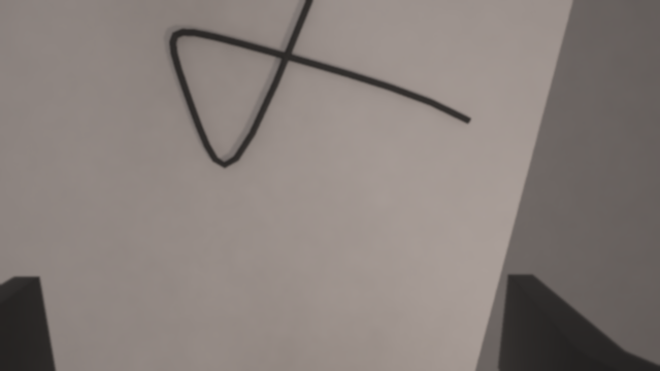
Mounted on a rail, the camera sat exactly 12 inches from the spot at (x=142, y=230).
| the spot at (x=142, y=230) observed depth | 12 inches. |
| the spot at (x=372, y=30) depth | 12 inches. |
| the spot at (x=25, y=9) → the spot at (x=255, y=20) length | 6 inches. |
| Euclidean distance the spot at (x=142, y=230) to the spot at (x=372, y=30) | 8 inches. |
